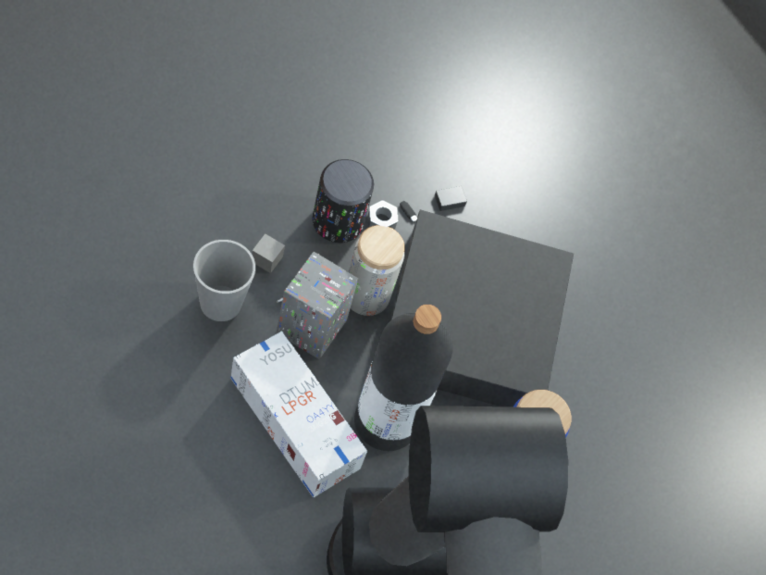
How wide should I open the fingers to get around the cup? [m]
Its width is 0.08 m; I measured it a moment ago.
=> 0.08
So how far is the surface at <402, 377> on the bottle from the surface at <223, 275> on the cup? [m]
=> 0.39
